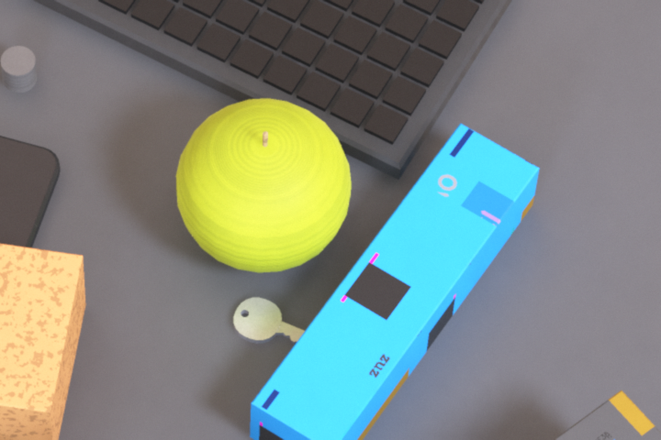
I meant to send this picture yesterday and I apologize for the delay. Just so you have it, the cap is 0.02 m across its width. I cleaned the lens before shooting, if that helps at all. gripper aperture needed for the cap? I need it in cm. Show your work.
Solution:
Real size ≈ 2.0 cm (your figure)
So the width is 2.0 cm.
